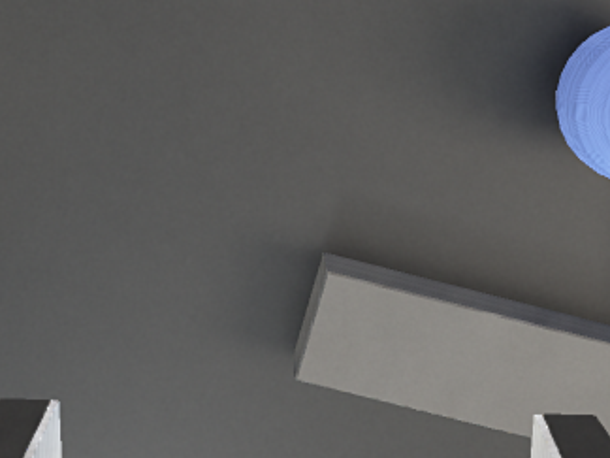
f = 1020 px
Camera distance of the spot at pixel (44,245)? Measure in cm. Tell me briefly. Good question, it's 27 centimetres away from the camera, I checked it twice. That's 27 centimeters.
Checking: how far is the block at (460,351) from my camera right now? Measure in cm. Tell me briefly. The camera is 26.7 centimeters from the block at (460,351).
